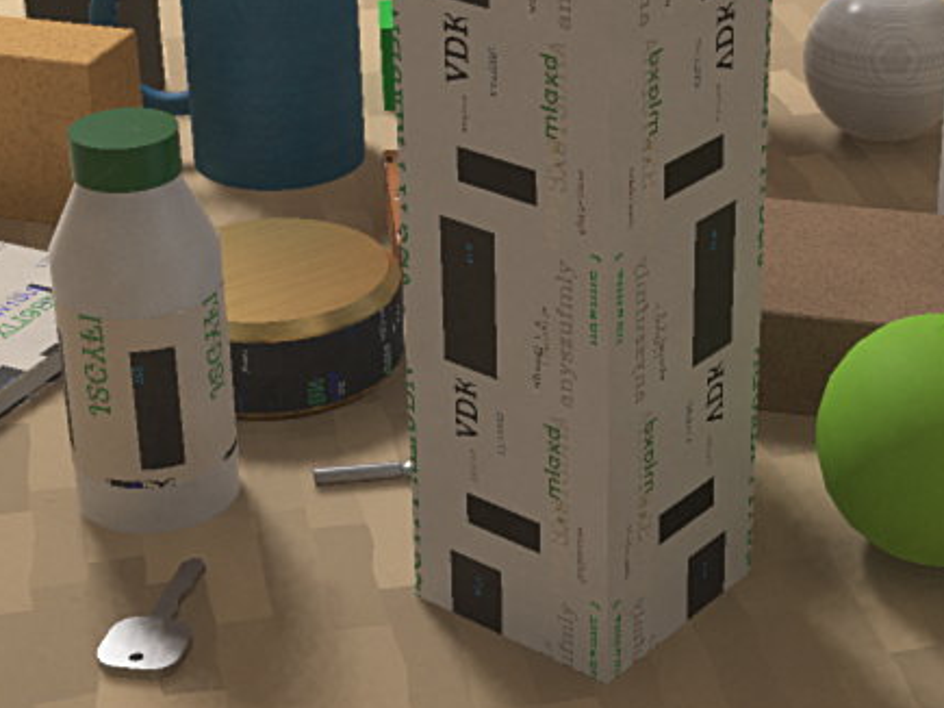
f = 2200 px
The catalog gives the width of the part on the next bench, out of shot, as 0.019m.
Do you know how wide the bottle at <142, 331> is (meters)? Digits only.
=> 0.046
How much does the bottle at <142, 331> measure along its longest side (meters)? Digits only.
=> 0.121
